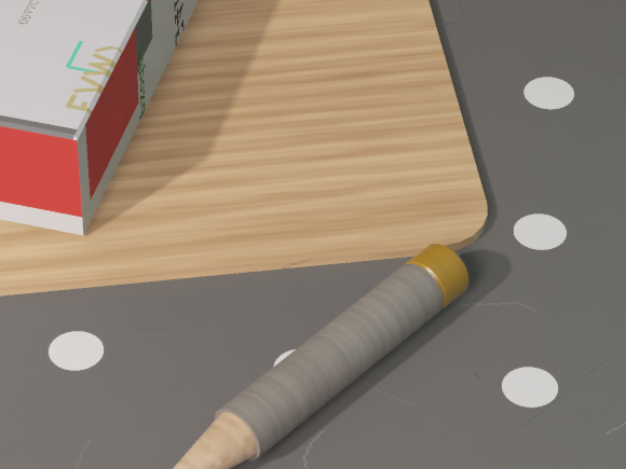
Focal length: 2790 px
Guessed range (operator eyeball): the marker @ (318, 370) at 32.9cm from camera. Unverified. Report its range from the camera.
55.7cm
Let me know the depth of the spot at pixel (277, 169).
61.5cm
